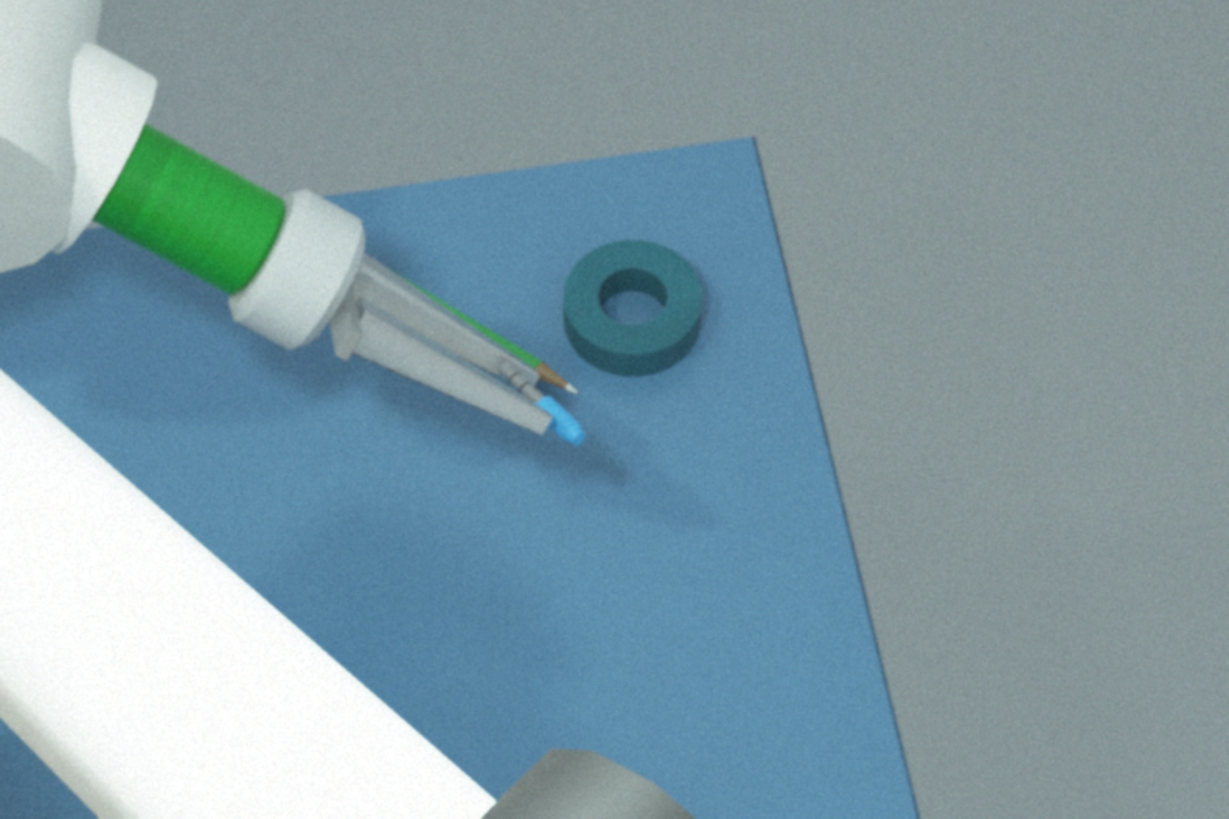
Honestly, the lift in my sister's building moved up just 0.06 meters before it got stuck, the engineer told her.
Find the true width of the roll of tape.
Roughly 0.06 meters.

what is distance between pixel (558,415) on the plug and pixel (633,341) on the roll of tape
Close to 0.16 meters.

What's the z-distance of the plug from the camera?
Depth: 1.65 meters.

